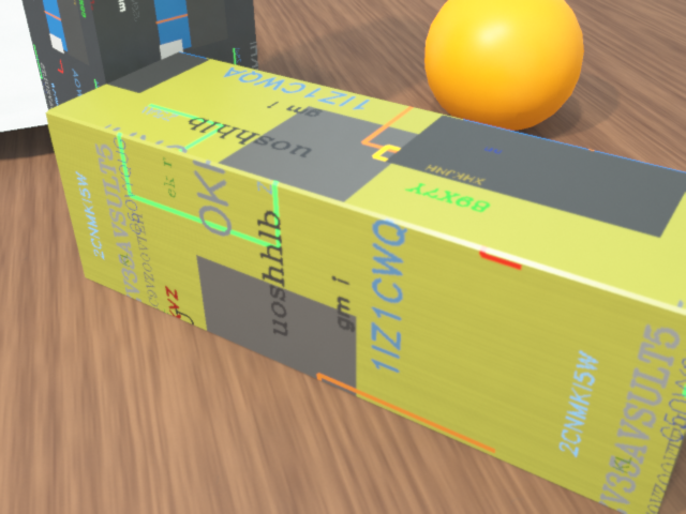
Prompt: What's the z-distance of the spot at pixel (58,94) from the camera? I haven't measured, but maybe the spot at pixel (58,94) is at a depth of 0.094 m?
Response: Around 0.342 m.

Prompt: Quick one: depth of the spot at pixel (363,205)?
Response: Somewhere near 0.207 m.

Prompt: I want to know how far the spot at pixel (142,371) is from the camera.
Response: 0.256 m, roughly.

